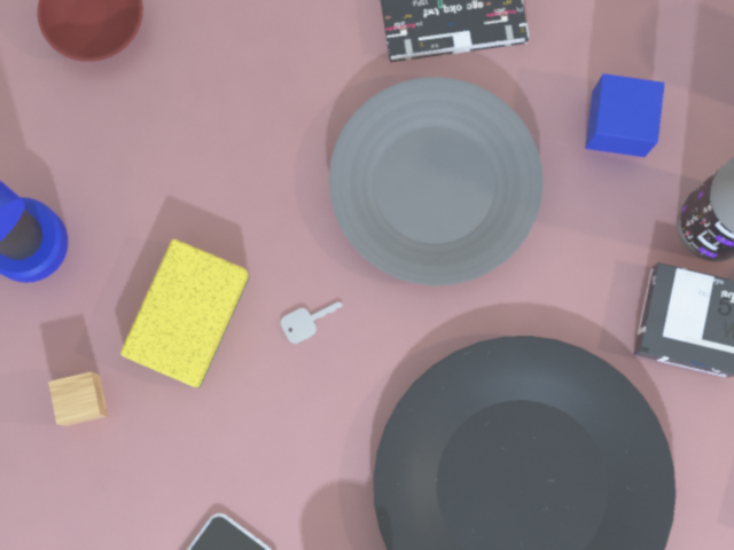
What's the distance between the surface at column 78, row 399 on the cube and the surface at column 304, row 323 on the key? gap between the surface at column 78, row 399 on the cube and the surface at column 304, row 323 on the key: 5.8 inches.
Measured in 3D, the distance from the surface at column 78, row 399 on the cube to the surface at column 304, row 323 on the key is 5.8 inches.
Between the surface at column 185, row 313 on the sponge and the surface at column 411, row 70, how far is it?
The segment joining the surface at column 185, row 313 on the sponge and the surface at column 411, row 70 has a length of 8.6 inches.
